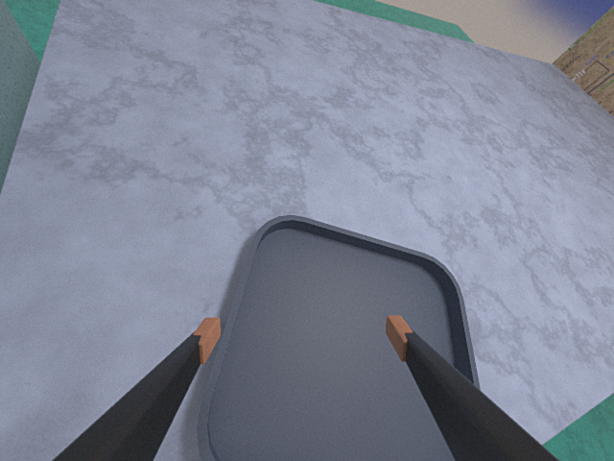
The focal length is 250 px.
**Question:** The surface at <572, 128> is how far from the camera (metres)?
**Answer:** 0.802 m

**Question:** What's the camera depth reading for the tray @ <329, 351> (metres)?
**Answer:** 0.255 m

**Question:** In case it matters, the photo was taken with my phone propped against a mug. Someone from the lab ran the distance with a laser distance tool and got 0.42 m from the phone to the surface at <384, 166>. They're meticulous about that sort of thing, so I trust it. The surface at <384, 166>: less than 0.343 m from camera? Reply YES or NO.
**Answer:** NO

